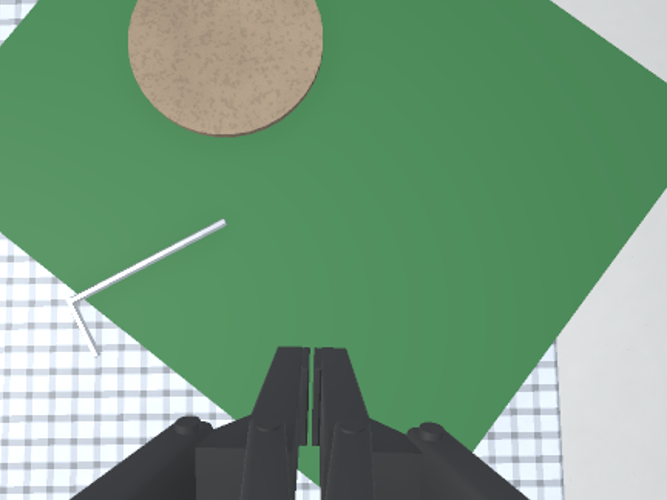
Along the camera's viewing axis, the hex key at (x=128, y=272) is 221 millimetres out.
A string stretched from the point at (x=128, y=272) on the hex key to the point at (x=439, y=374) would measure 157 millimetres.
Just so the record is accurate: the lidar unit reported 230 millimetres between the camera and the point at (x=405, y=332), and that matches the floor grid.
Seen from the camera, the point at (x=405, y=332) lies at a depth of 230 millimetres.
